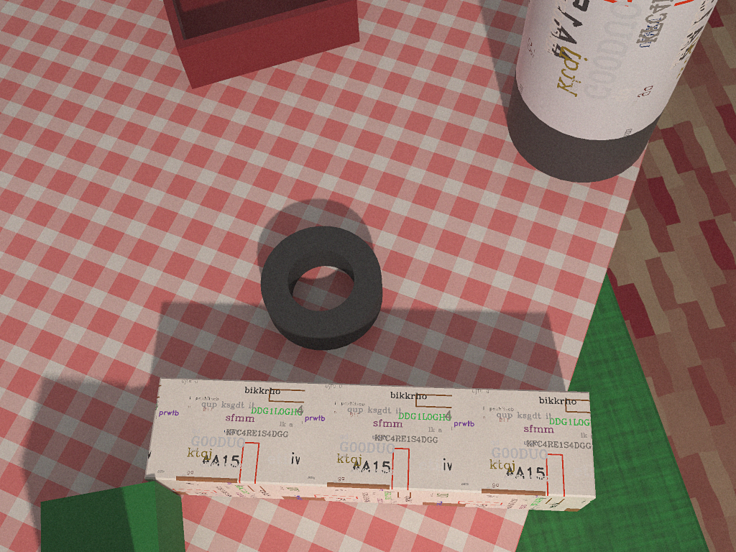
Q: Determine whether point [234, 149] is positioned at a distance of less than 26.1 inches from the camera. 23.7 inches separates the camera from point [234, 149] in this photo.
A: yes
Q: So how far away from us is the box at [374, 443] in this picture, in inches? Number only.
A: 17.9
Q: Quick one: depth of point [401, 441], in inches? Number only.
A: 17.9
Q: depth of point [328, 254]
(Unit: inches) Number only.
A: 21.4
